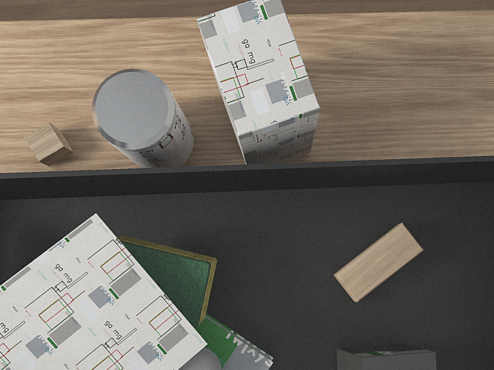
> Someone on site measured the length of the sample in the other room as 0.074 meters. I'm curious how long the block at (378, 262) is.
0.081 meters
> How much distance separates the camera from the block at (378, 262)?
0.589 meters
